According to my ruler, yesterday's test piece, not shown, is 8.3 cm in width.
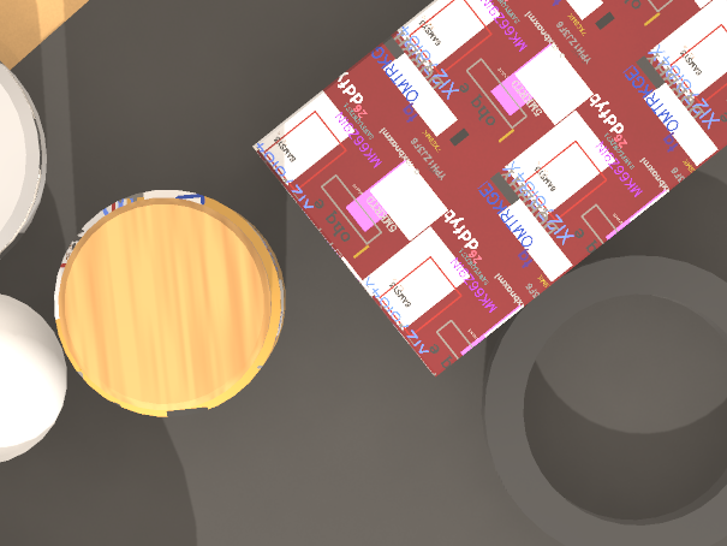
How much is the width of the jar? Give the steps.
Distance ~ 98.5 cm
Endpoints: (68, 248), (267, 358)
Apparent size = sqrt((267 - 68)**2 + (358 - 248)**2) = 227 px
Focal length ~ 3280 px
True size = distance * apparent size / focal length = 98.5 * 227 / 3280 = 6.8 cm
